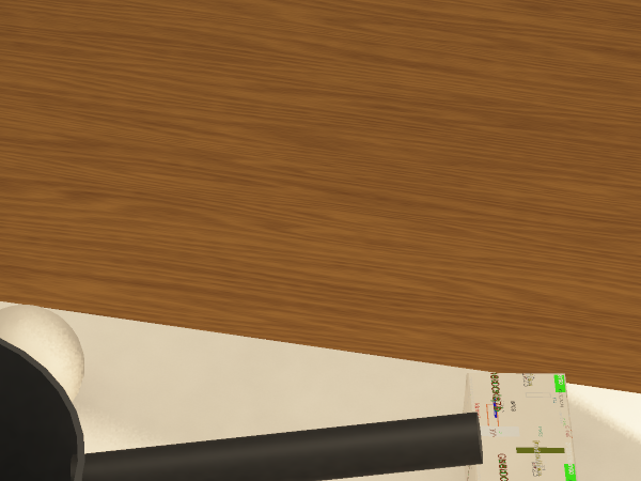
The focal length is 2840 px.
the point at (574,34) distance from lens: 275 cm
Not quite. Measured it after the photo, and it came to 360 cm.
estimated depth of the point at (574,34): 360 cm
